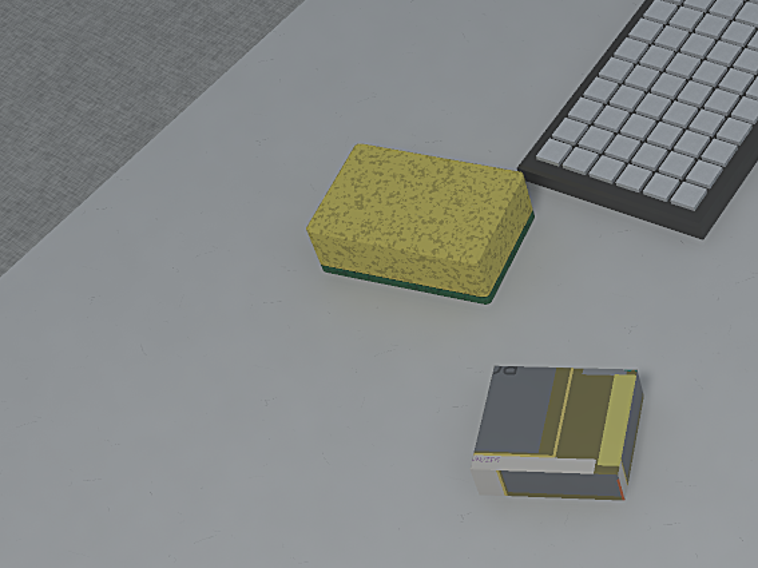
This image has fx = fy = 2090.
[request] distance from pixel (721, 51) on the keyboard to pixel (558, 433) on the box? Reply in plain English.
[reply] From pixel (721, 51) on the keyboard to pixel (558, 433) on the box it is 0.308 metres.
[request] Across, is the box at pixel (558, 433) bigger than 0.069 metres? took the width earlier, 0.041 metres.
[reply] No
